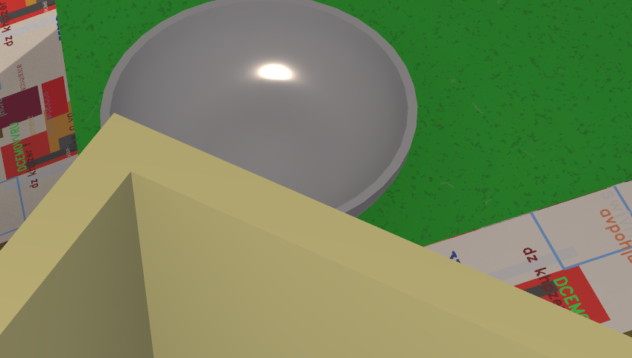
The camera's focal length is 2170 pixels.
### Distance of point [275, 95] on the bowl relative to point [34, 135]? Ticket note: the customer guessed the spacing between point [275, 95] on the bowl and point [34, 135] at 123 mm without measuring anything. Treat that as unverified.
Straight line: 126 mm.

